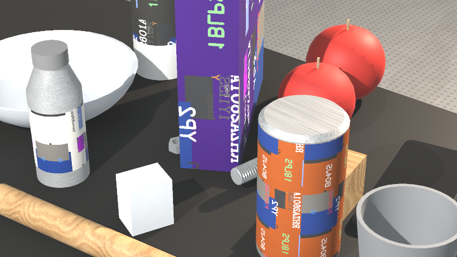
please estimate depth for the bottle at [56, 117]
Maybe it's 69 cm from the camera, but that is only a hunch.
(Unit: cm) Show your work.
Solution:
Real size ≈ 12.9 cm
Endpoints: (47, 40), (65, 187)
Size in the image = √((65 - 47)² + (187 - 40)²) = 148 px
Focal length ≈ 920 px
Distance = focal length · real size / size in the image = 920 · 12.9 / 148 = 80.2 cm
